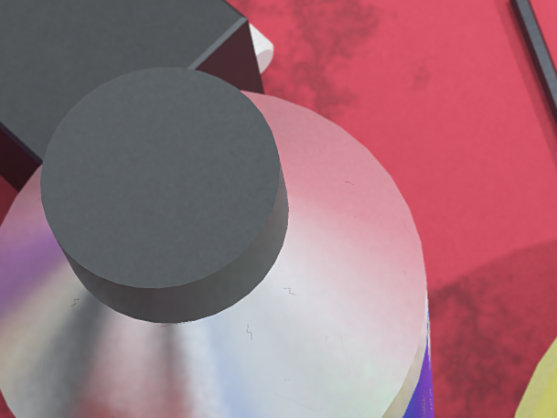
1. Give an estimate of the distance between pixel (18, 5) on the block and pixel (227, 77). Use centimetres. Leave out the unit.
4.1
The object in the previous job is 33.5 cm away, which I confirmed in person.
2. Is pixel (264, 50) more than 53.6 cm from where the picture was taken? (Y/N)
N
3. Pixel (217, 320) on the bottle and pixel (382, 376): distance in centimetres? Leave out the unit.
3
